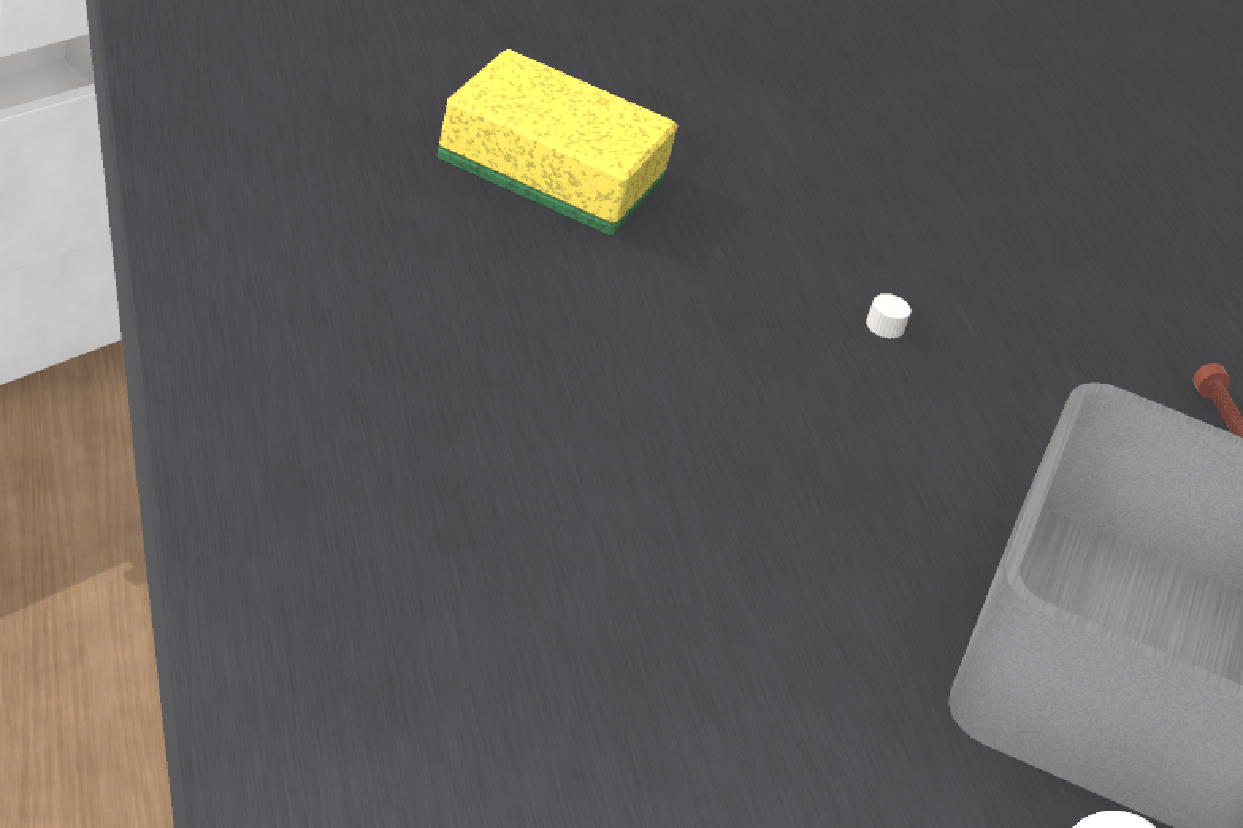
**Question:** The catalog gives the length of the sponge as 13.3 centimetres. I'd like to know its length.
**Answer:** 13.3 centimetres.

